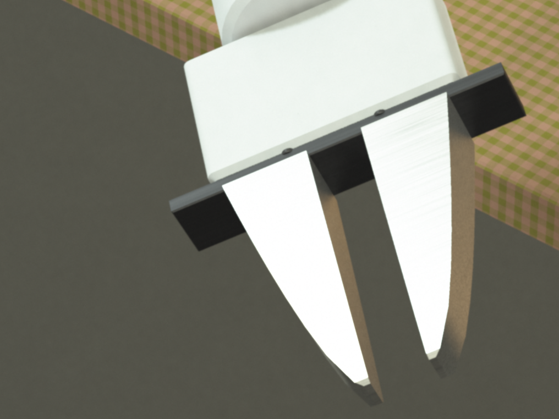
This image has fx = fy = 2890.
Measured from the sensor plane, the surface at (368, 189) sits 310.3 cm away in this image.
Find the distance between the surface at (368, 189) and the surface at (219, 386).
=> I get 32.6 cm.
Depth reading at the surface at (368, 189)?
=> From what you told me, 310.3 cm.
